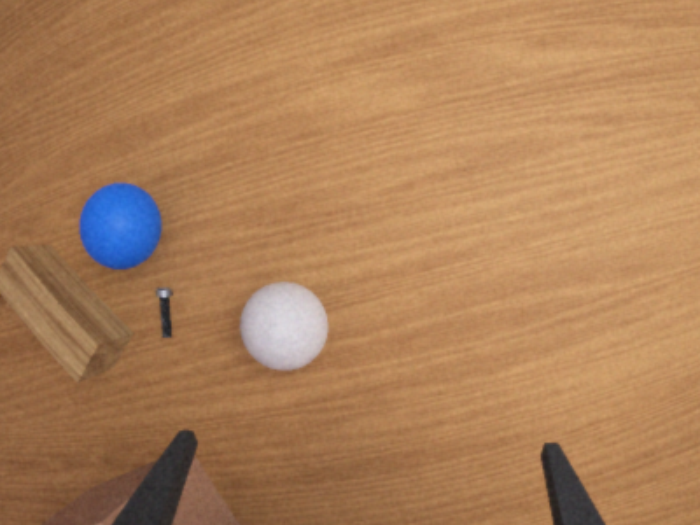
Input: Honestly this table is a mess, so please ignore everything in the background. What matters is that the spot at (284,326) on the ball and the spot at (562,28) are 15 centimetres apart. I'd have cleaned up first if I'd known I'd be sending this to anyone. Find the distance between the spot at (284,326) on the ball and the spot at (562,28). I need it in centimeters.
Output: 15
